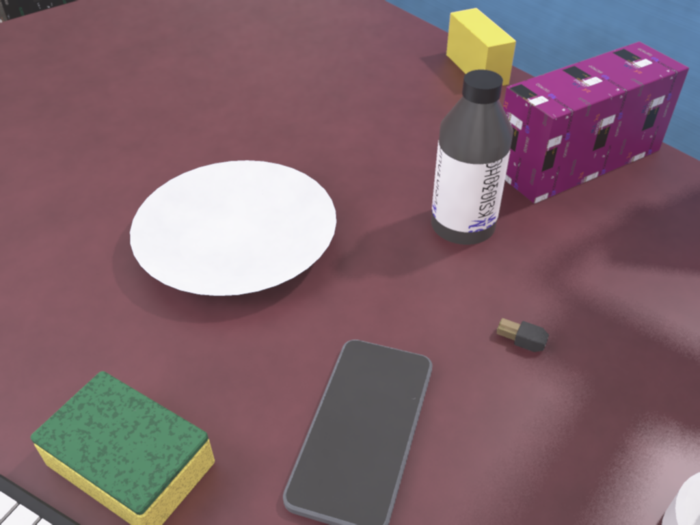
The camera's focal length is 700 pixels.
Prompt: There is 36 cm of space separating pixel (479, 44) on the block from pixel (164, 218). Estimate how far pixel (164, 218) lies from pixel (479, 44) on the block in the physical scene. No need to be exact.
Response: 36 cm

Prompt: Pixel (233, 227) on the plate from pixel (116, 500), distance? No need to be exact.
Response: Approximately 25 cm

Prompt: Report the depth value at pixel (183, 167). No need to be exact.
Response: Approximately 63 cm

